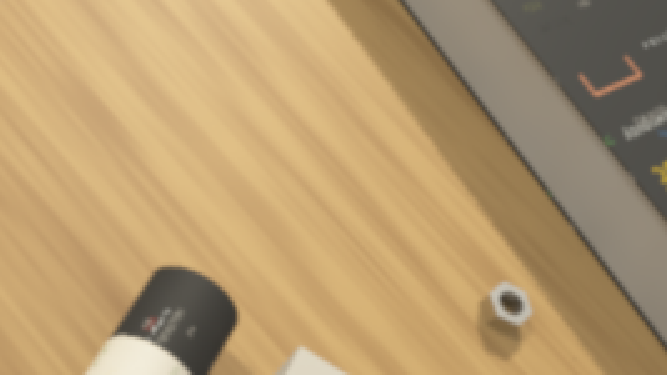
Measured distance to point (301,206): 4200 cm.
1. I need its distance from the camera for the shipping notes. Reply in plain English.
4200 cm can't be right. It looks like about 30.3 cm.
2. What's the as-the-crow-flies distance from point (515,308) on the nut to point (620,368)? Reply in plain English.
Somewhere around 4 cm.
